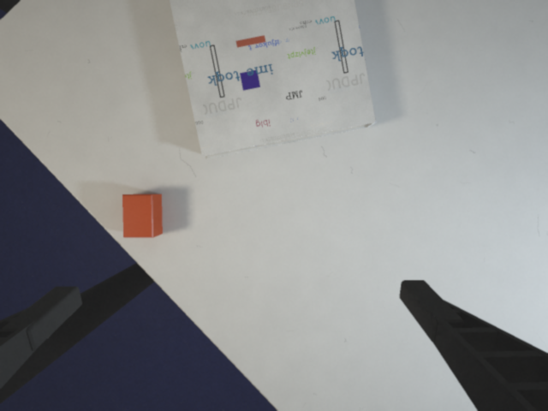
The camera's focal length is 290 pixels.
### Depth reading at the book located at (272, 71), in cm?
25.8

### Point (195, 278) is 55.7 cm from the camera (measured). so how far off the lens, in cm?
55.7

